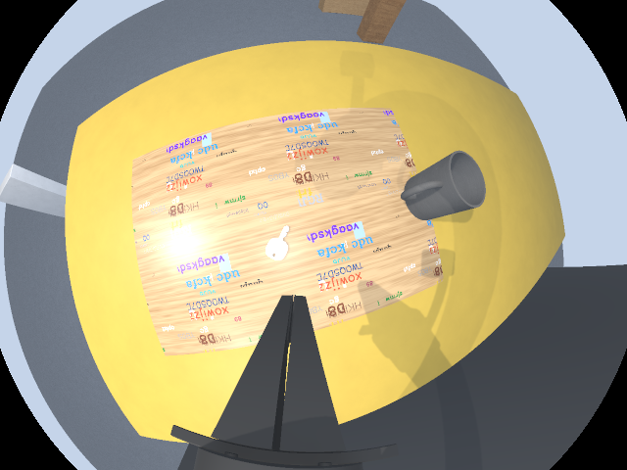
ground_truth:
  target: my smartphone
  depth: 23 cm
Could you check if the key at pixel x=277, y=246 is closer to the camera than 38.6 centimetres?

yep

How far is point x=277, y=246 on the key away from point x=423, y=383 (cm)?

37.5 centimetres

